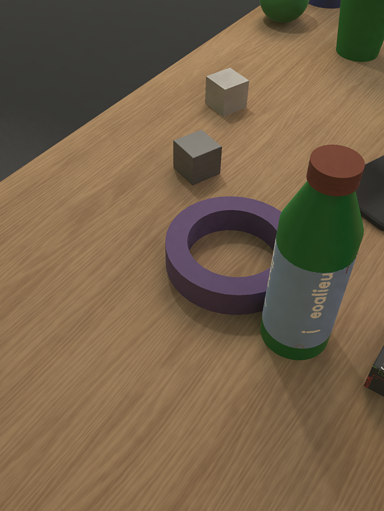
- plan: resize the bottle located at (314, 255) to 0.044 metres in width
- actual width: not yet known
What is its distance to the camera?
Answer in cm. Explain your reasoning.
True span ≈ 5.0 cm
Edges: (275, 239), (353, 264)
Span in the image = √((353 - 275)² + (264 - 239)²) = 82 px
Focal length ≈ 580 px
Depth = focal length × true span / span in the image = 580 × 5.0 / 82 = 35.4 cm
